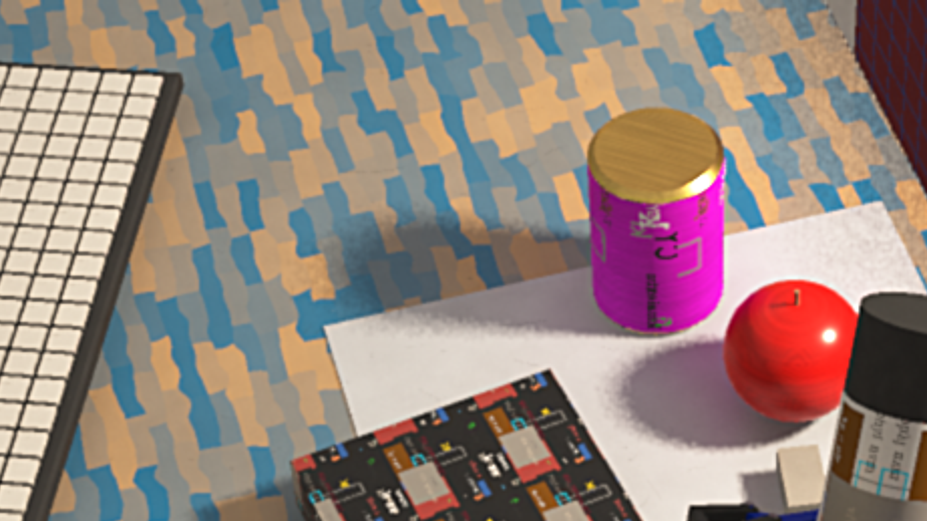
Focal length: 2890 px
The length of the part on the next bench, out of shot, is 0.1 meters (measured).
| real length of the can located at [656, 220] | 0.13 meters |
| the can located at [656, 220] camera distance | 1.54 meters |
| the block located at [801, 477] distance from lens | 1.52 meters |
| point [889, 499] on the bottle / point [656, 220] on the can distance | 0.34 meters |
